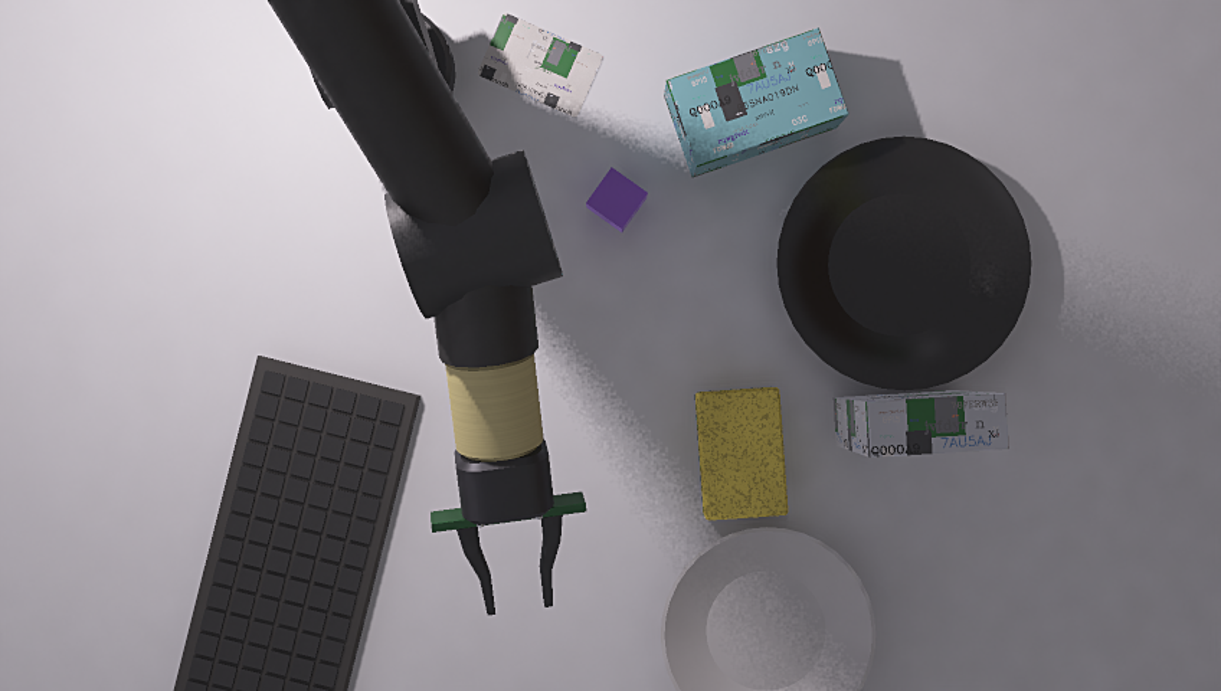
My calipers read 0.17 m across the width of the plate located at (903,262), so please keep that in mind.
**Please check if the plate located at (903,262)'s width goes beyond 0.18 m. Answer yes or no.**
no

